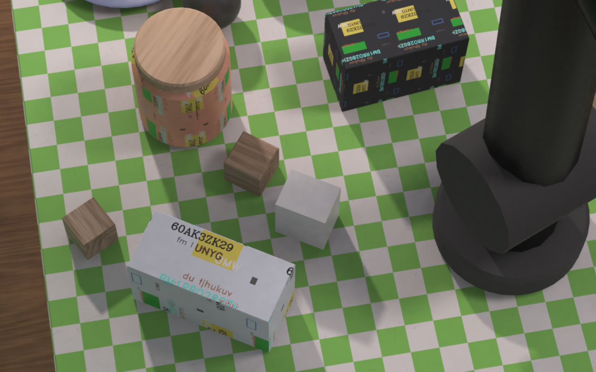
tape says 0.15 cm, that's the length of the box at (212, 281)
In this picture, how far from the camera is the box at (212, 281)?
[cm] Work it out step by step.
0.15 cm can't be right, so I'll go by the picture.
True size: about 14.6 cm
Endpoints: (135, 249), (287, 311)
Size in pixels = sqrt((287 - 135)^2 + (311 - 249)^2) = 164 px
Focal length: about 1610 px
Distance = focal length * true size / size in pixels = 1610 * 14.6 / 164 = 143.3 cm
